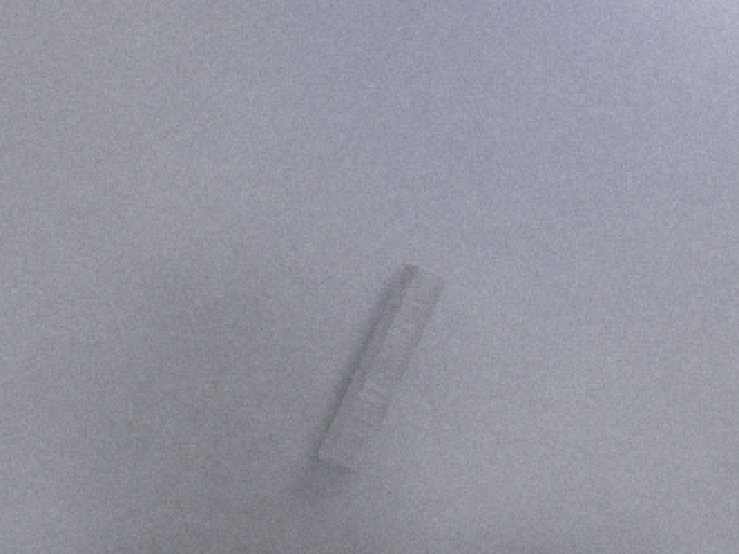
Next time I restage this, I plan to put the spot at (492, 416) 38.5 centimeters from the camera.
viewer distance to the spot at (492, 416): 19.9 centimeters.
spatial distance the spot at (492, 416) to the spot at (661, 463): 2.8 centimeters.
